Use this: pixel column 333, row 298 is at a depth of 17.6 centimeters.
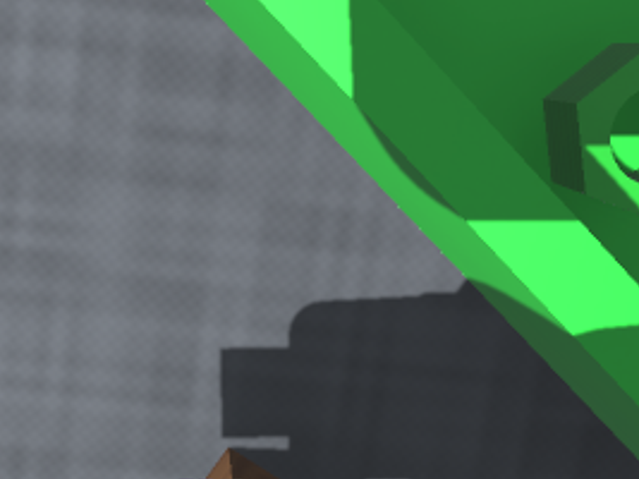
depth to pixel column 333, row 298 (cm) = 17.6
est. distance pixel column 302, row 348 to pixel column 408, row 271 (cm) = 2.6
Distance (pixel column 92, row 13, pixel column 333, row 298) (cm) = 7.3
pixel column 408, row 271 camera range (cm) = 17.7
